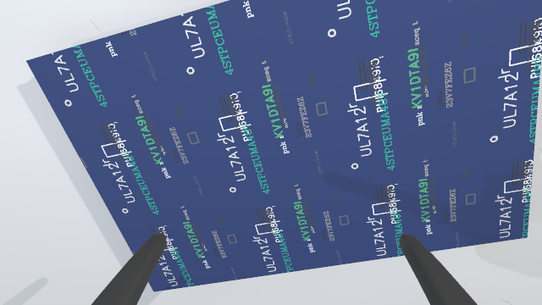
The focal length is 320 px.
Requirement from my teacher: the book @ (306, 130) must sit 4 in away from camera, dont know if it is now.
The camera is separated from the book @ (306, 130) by 7 in.
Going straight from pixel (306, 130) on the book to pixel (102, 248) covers 7 in.
